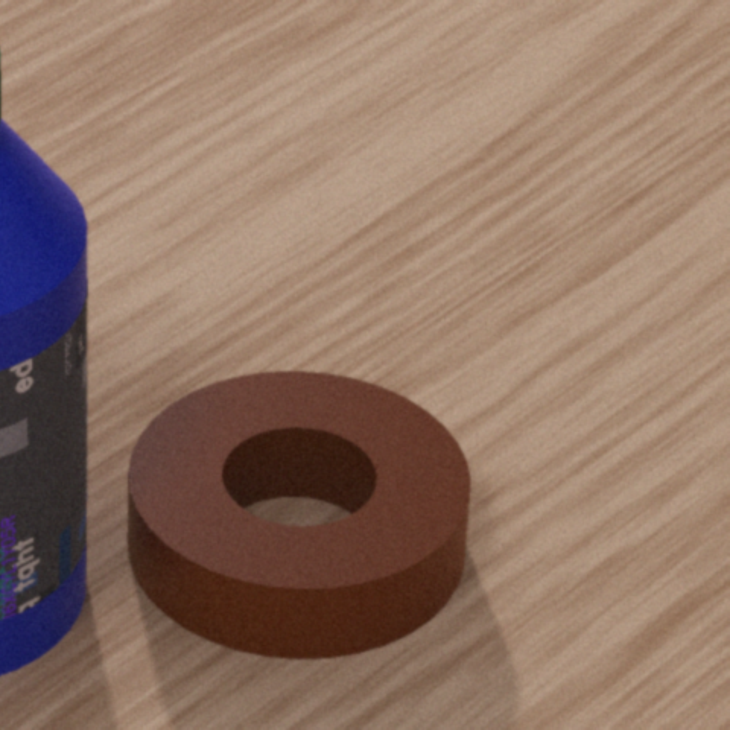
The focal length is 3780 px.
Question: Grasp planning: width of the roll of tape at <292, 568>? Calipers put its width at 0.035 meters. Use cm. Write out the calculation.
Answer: Physical size ≈ 3.5 cm, as given
So the width is 3.5 cm.
